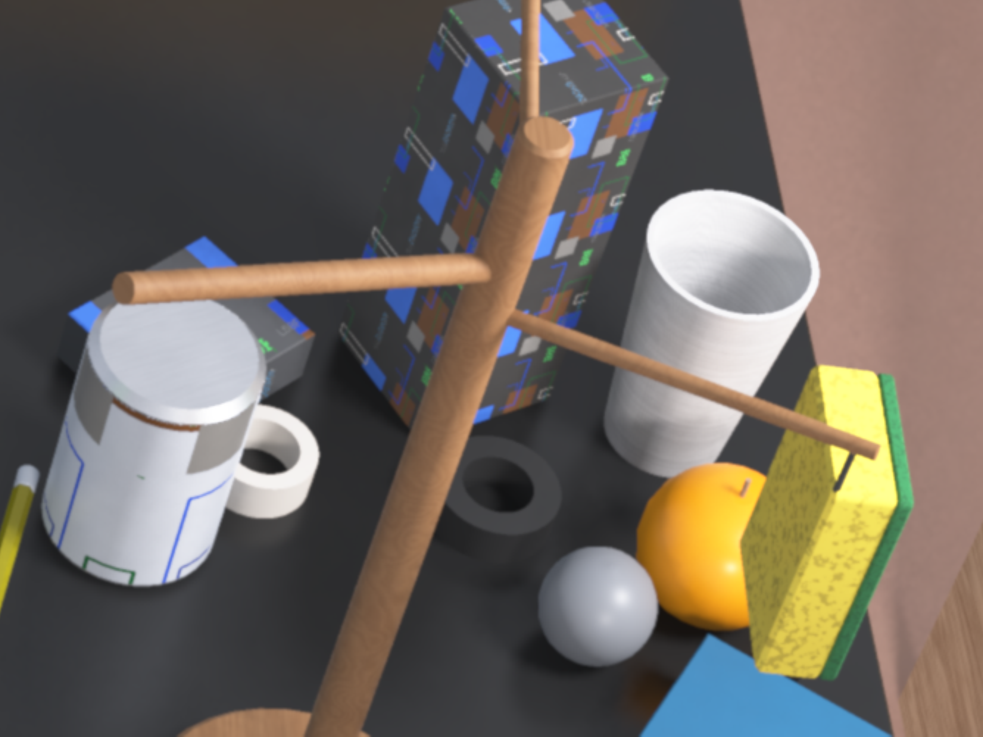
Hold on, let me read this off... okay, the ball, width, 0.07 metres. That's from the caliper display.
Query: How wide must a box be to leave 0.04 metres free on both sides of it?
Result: 0.15 metres
